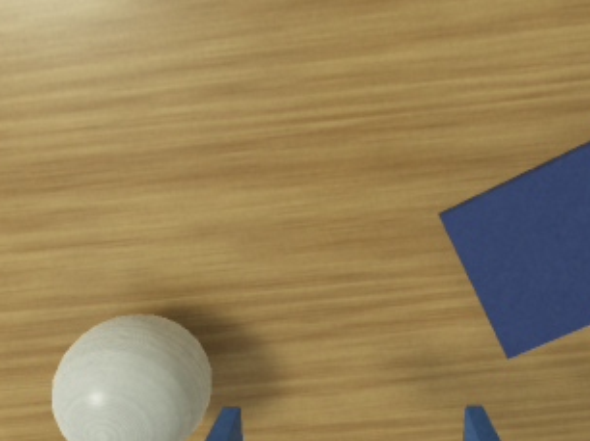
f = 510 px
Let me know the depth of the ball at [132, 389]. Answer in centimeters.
18
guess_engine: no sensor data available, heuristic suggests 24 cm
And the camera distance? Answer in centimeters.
18
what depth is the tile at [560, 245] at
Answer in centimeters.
19.1
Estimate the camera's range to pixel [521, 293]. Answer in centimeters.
19.9
